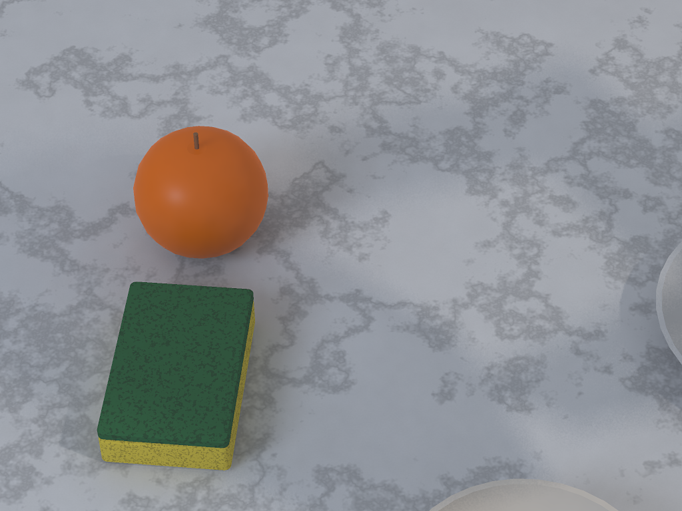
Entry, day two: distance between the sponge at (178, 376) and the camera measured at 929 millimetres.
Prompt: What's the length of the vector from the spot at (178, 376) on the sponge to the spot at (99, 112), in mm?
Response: A string stretched from the spot at (178, 376) on the sponge to the spot at (99, 112) would measure 229 millimetres.

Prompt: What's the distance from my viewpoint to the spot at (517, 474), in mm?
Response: Measured from the camera, the spot at (517, 474) is 918 millimetres away.

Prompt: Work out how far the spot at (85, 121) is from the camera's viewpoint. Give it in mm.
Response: Along the camera's viewing axis, the spot at (85, 121) is 1091 millimetres out.

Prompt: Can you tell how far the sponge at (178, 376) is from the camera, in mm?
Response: Along the camera's viewing axis, the sponge at (178, 376) is 929 millimetres out.

